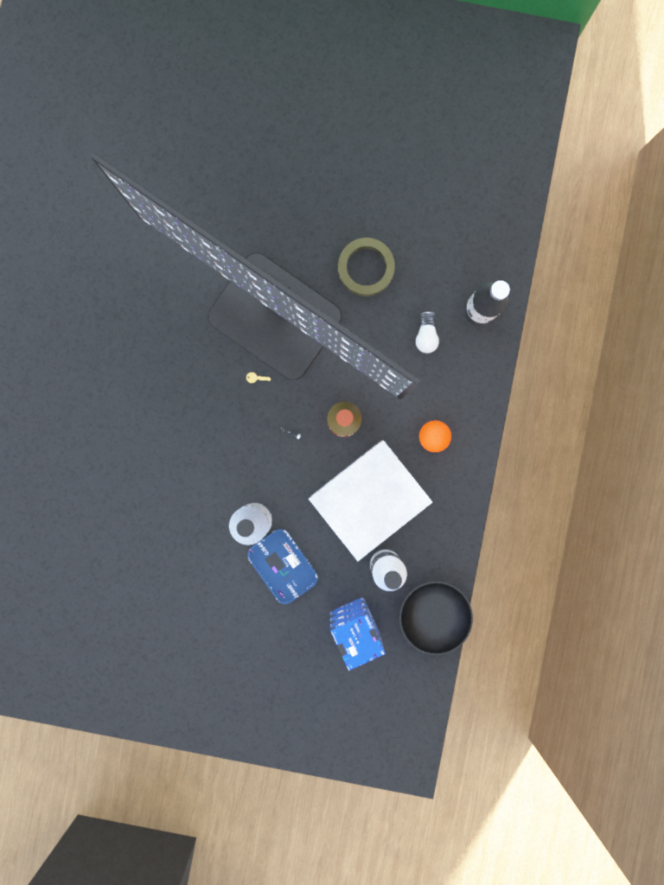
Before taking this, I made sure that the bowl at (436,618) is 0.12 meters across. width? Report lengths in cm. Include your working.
Real size ≈ 12.0 cm (your figure)
No estimate is needed, so the answer is 12.0 cm.
